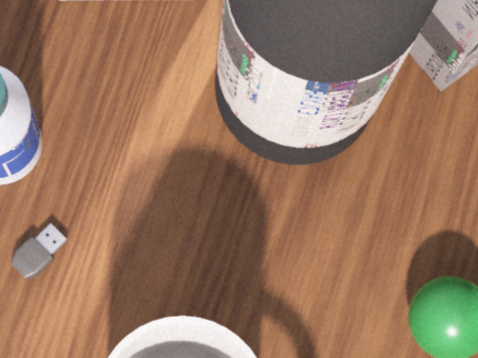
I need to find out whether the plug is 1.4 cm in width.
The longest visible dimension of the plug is 2.9 cm.
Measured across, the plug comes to 1.7 cm.
